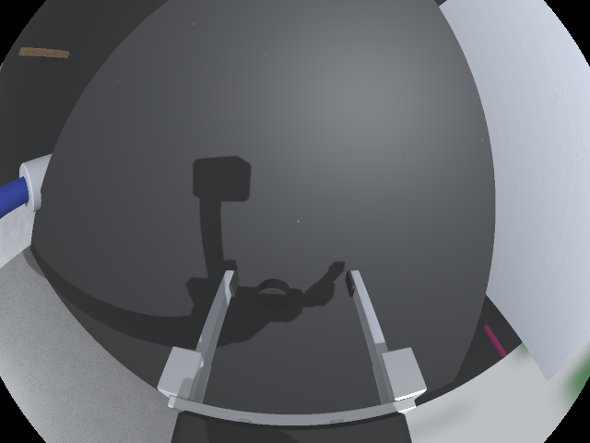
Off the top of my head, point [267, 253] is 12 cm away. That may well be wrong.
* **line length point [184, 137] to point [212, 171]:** 3 cm
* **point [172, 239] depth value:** 16 cm
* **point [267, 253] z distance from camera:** 17 cm
